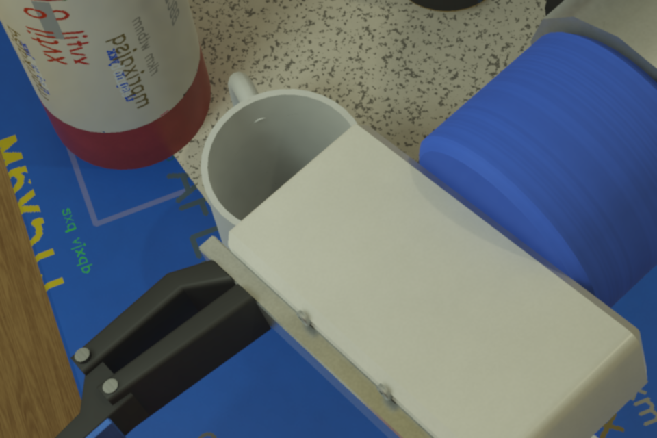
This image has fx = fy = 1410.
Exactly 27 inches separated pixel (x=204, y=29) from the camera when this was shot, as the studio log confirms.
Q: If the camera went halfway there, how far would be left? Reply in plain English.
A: That comes to 13.5 inches.
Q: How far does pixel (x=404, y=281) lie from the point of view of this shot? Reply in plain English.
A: Depth: 13.1 inches.
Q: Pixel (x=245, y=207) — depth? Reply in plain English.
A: The depth is 24.5 inches.
